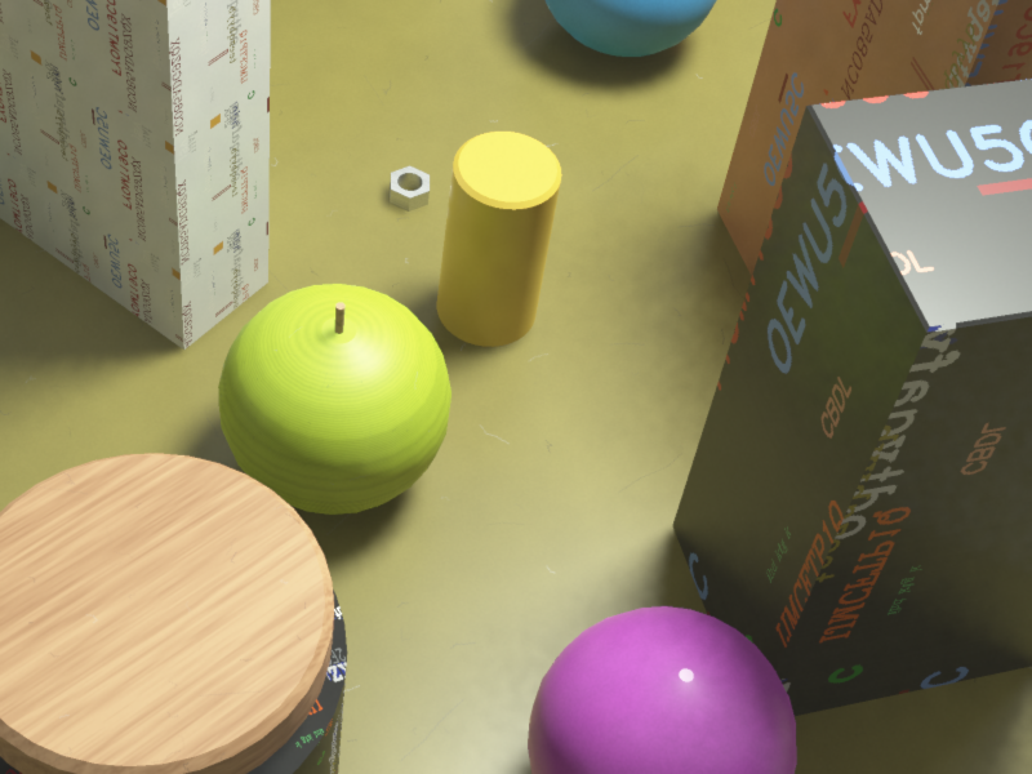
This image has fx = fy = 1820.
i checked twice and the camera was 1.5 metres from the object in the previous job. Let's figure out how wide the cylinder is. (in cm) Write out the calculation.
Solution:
Distance ≈ 53.9 cm
Edge pixels: (446, 232), (547, 245)
Apparent size = √((547 − 446)² + (245 − 232)²) = 102 px
True size = distance × apparent size / focal length = 53.9 × 102 / 1820 = 3.0 cm
